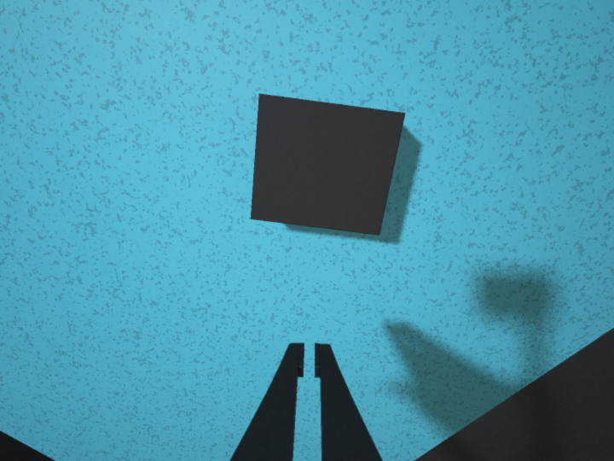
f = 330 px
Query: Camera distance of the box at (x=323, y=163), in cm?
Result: 20.1 centimetres
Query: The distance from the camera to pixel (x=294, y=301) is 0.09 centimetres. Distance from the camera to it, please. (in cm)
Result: That 0.09 centimetres doesn't fit this picture. I'd estimate 28.5 centimetres.
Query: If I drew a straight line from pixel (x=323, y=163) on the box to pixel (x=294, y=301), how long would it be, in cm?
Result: 13.4 centimetres
